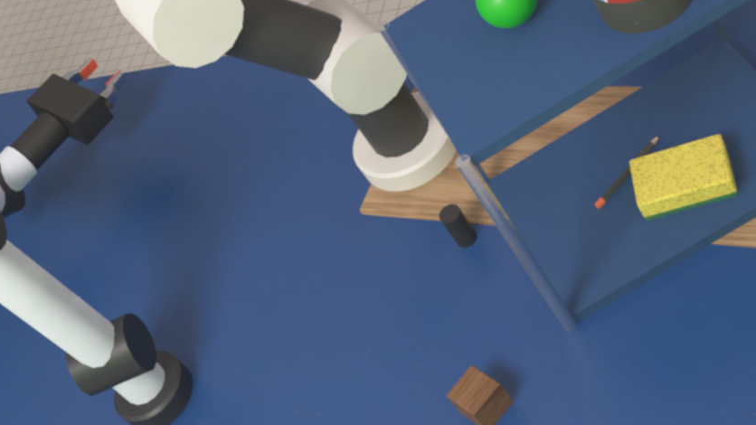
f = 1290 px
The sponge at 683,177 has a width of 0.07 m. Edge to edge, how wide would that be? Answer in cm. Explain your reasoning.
Real size ≈ 7.0 cm (your figure)
So the width is 7.0 cm.
